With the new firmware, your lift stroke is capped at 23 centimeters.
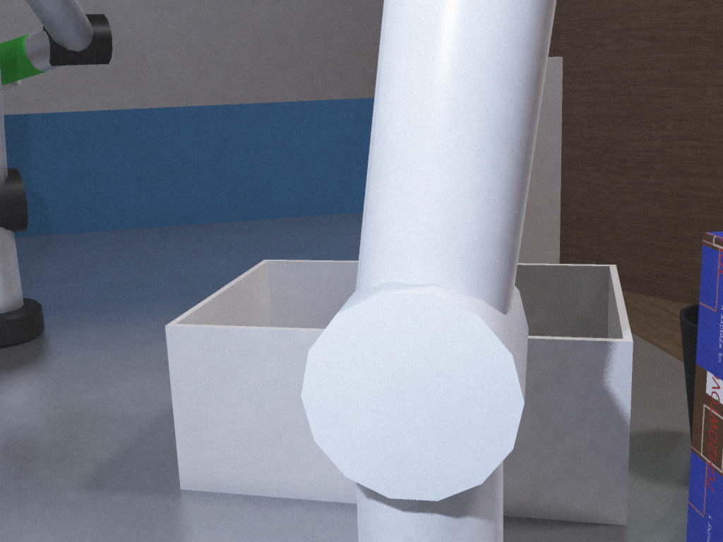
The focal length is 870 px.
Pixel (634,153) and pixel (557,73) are 124.6 centimeters apart.
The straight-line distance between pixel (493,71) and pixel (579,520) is 33.1 centimeters.
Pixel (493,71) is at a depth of 32.6 centimeters.
